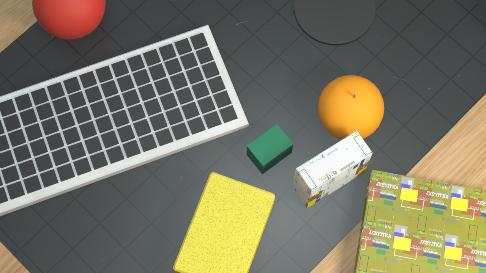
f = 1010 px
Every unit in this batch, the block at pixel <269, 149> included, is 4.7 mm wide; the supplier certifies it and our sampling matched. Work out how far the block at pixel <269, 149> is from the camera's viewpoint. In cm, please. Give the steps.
4.7 mm can't be right, so I'll go by the picture.
Real size ≈ 4.7 cm
Opposite edges: (252, 161), (286, 136)
Size in pixels = √((286 - 252)² + (161 - 136)²) = 42 px
Distance from the camera = focal length · real size / size in pixels = 1010 · 4.7 / 42 = 113.0 cm
